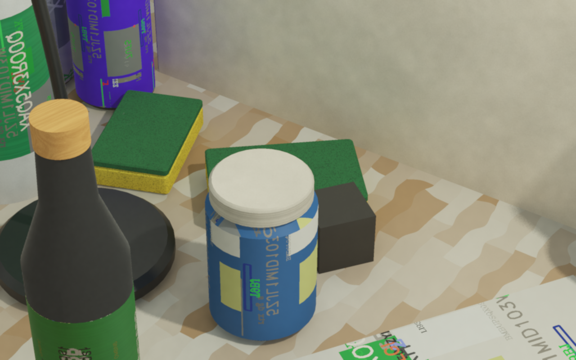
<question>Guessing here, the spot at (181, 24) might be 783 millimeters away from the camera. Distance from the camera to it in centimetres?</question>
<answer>108.6 cm or so.</answer>
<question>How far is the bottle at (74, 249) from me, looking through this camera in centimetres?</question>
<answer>69.8 cm from the camera.</answer>
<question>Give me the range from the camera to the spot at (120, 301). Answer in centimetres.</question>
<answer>Roughly 72.7 cm from the viewpoint.</answer>
